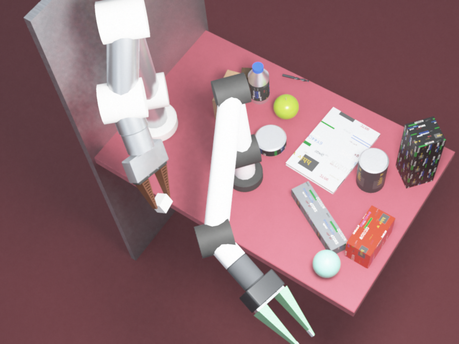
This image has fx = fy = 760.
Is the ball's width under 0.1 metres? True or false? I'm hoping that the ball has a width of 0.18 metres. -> True.
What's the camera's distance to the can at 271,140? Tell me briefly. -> 2.01 metres.
